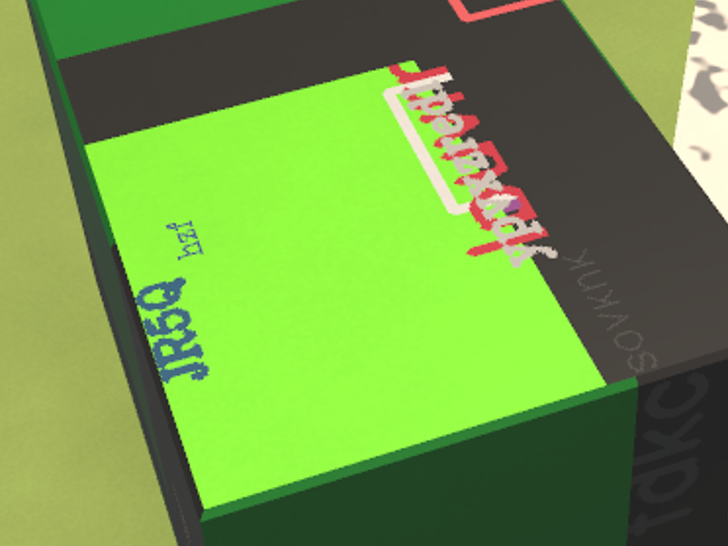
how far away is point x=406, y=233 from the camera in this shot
about 19.9 centimeters
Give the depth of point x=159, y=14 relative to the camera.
about 23.3 centimeters
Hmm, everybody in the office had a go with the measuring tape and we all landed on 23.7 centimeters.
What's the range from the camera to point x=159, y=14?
23.7 centimeters
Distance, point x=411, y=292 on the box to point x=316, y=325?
about 1.2 centimeters
